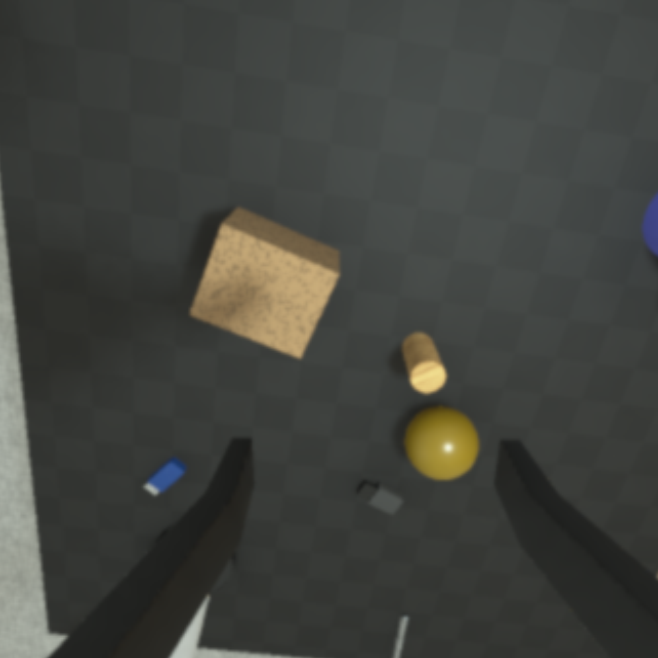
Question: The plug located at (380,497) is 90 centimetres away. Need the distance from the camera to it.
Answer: 90 centimetres

